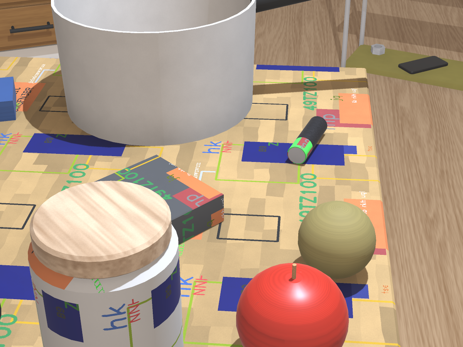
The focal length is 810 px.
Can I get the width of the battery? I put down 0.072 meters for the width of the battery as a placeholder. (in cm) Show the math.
Distance from the camera ~ 74.4 cm
Endpoints: (299, 134), (315, 145)
Span in pixels = sqrt((315 - 299)**2 + (145 - 134)**2) = 19 px
Actual span = distance from the camera * span in pixels / focal length = 74.4 * 19 / 810 = 1.7 cm
